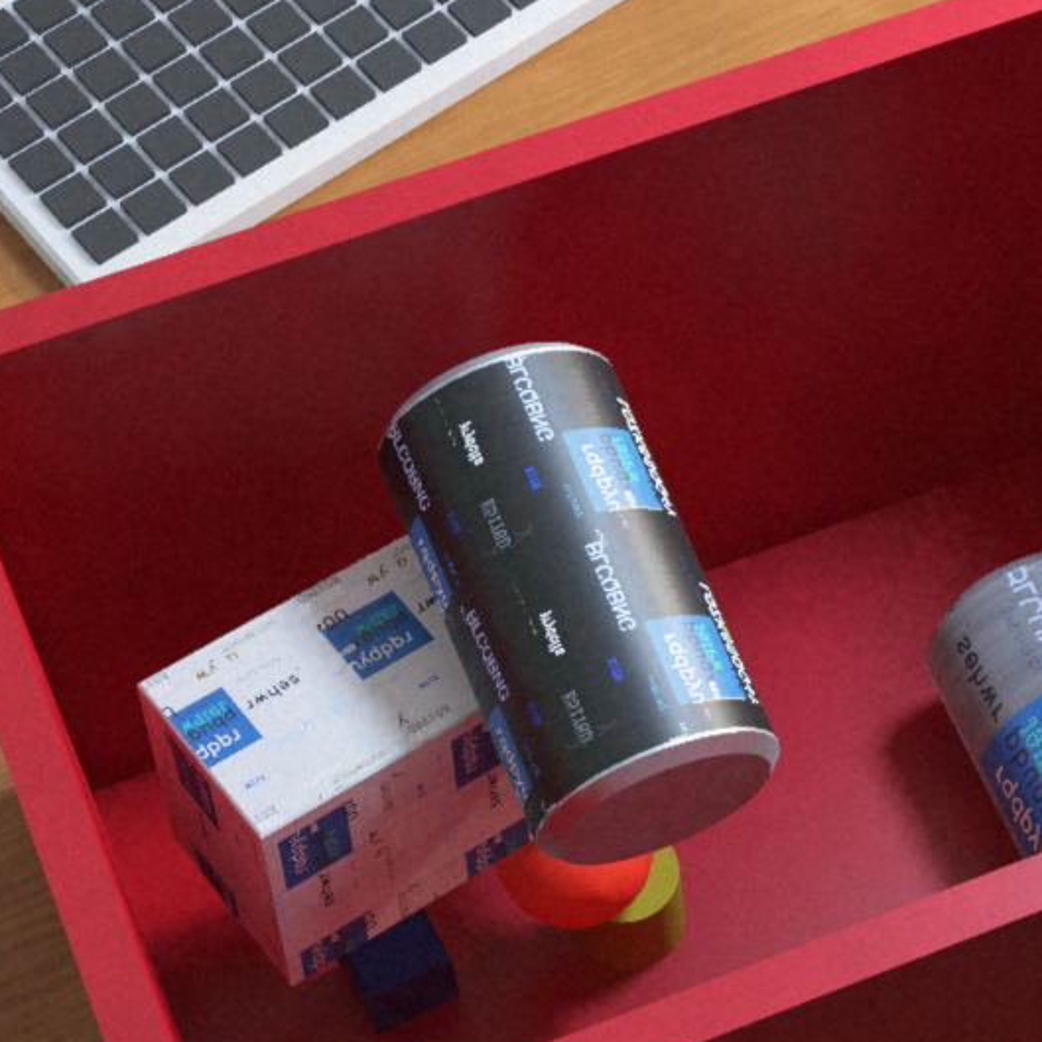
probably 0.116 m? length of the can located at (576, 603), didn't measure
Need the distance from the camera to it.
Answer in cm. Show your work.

Actual size ≈ 13.3 cm
Opposite edges: (467, 363), (678, 841)
Size in pixels = √((678 − 467)² + (841 − 363)²) = 522 px
Focal length ≈ 3640 px
Distance = focal length × actual size / size in pixels = 3640 × 13.3 / 522 = 92.7 cm
